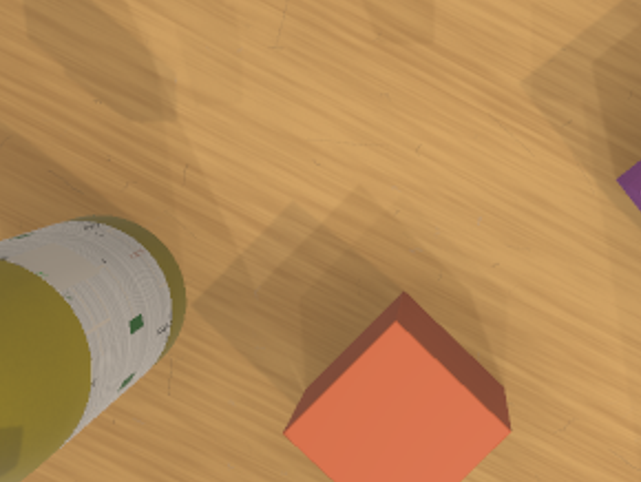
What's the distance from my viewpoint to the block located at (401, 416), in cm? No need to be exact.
Approximately 25 cm
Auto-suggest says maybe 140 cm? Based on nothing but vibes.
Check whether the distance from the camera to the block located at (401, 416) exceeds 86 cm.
No
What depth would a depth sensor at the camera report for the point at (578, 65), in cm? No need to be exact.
Approximately 27 cm
